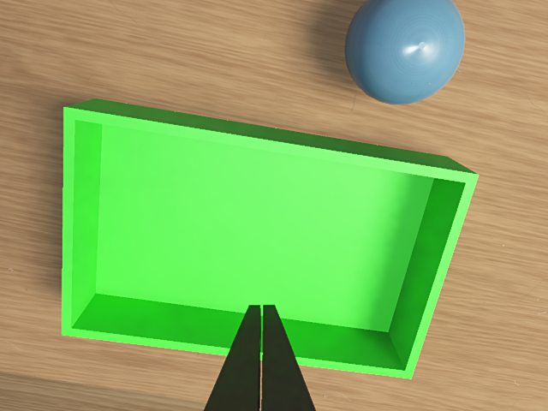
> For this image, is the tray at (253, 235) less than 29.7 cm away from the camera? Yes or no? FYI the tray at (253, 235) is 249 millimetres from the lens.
yes
